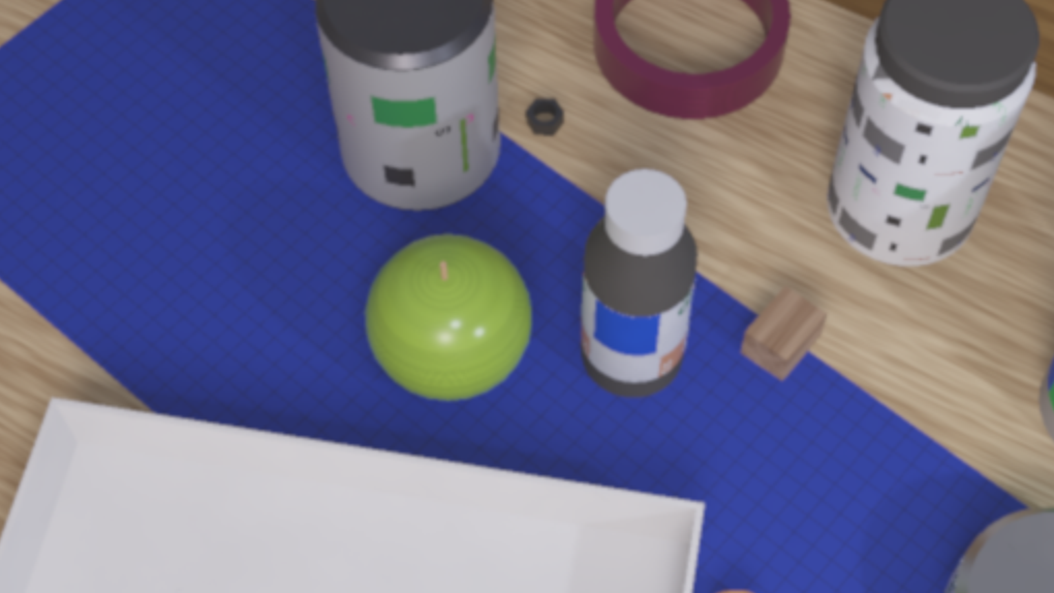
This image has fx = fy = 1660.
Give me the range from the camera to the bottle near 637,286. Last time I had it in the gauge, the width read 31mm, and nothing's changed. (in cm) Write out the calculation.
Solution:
Actual size: about 3.1 cm (your figure)
Opposite edges: (582, 279), (694, 288)
Size in pixels = sqrt((694 - 582)^2 + (288 - 279)^2) = 112 px
Depth = focal length * actual size / size in pixels = 1660 * 3.1 / 112 = 45.9 cm
